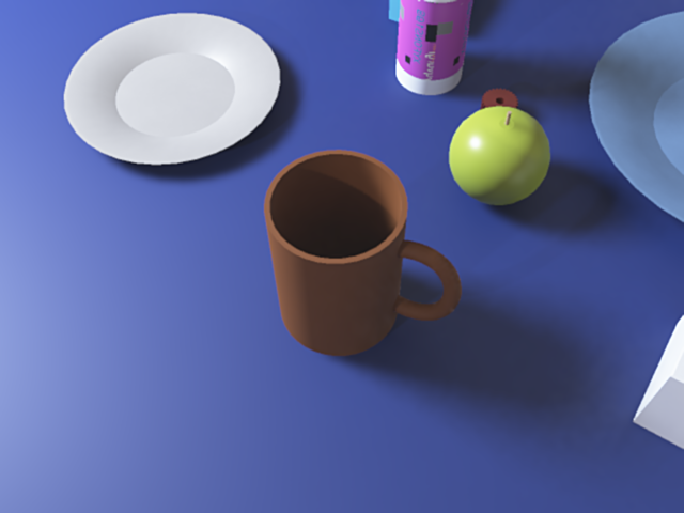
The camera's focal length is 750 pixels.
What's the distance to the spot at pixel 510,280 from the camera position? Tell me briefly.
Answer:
The z-distance from the camera to the spot at pixel 510,280 is 484 mm.
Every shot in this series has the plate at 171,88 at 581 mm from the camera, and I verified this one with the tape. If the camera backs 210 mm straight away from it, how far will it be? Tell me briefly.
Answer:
That would be 791 mm.
